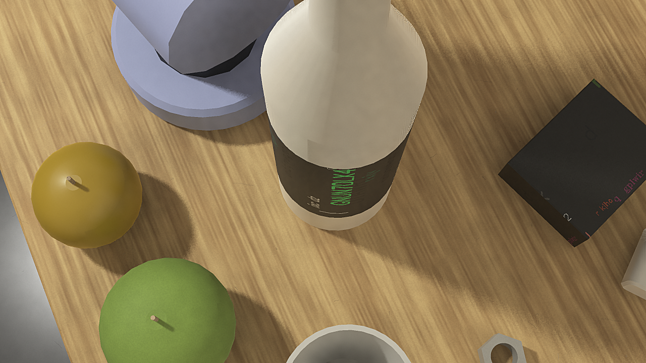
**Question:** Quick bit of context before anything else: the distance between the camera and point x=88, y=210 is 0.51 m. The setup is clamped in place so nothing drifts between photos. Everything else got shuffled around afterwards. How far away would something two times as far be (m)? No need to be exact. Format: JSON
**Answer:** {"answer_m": 1.02}

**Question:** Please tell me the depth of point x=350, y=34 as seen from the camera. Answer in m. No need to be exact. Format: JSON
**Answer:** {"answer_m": 0.32}

